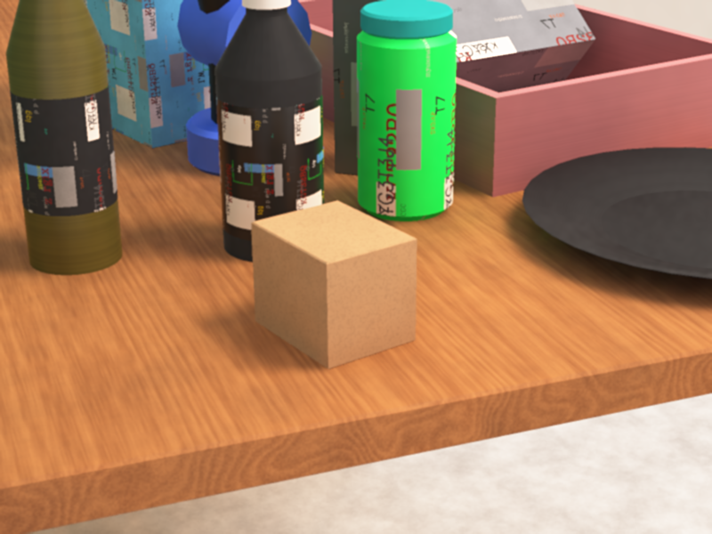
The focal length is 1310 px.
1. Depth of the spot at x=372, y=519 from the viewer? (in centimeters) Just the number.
212
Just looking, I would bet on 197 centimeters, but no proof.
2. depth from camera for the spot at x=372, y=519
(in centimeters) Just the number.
212
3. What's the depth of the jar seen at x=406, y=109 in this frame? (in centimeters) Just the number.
87
